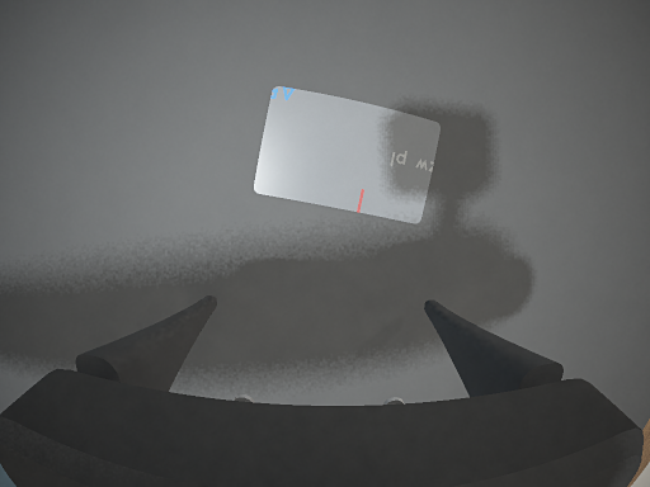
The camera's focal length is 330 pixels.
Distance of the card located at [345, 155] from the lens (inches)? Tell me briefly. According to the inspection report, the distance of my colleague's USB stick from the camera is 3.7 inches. 6.1 inches from the camera.
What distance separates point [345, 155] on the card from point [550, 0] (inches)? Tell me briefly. That's roughly 7 inches.
